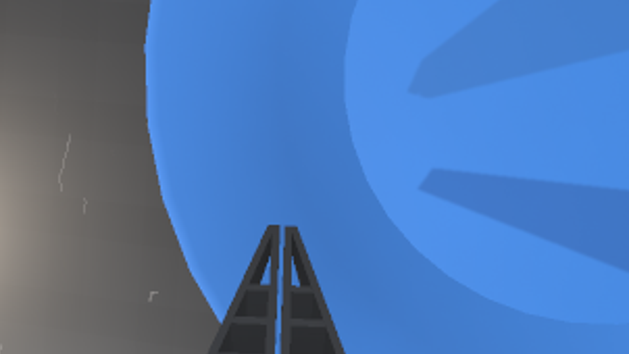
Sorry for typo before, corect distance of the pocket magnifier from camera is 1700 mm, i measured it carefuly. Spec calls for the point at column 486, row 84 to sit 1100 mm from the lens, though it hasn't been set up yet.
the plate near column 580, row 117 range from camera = 180 mm
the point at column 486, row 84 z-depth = 182 mm
